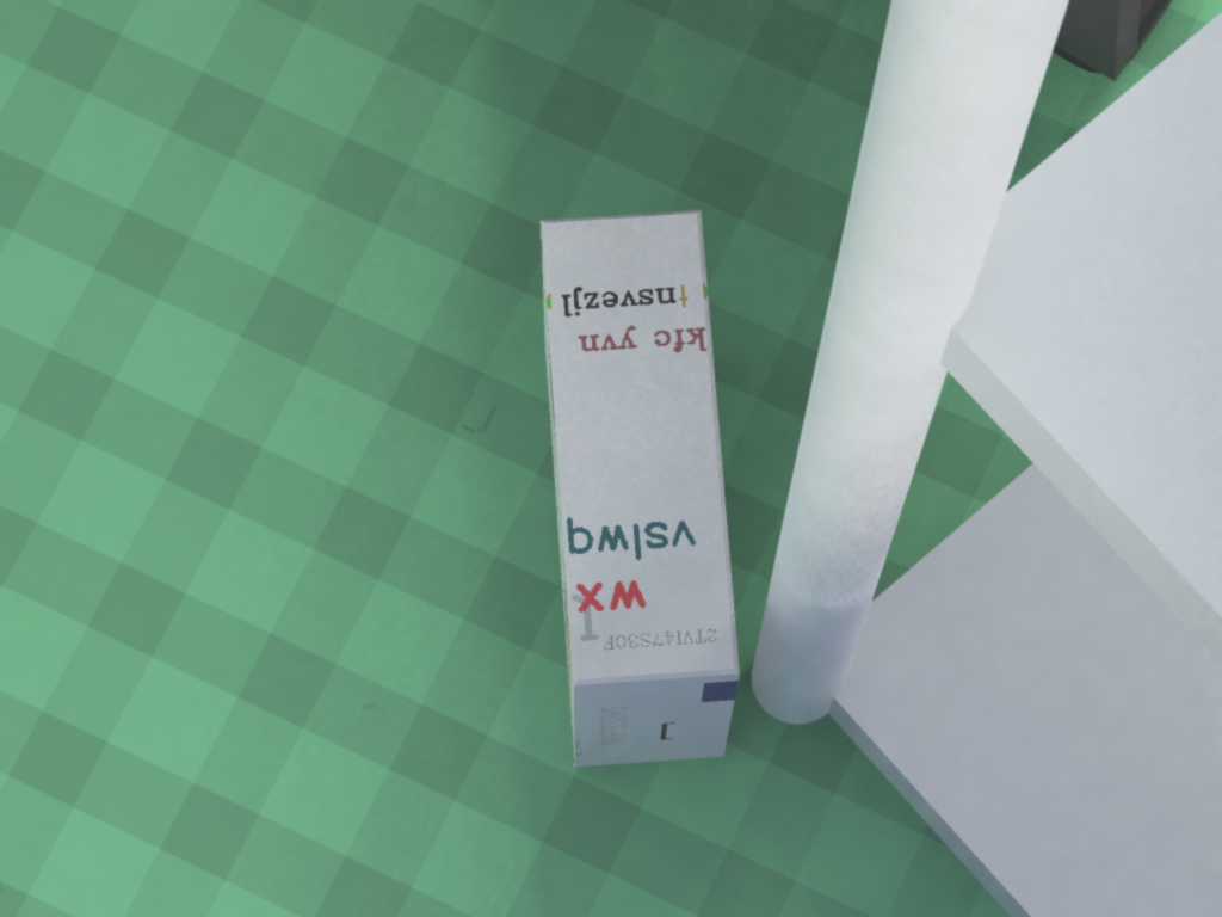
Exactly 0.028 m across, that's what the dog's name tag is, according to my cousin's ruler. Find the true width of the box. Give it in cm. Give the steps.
Distance ≈ 61.9 cm
Edge pixels: (556, 493), (722, 482)
Size in pixels = √((722 − 556)² + (493 − 482)²) = 166 px
Focal length ≈ 3620 px
True size = distance × size in pixels ÷ focal length = 61.9 × 166 ÷ 3620 = 2.8 cm
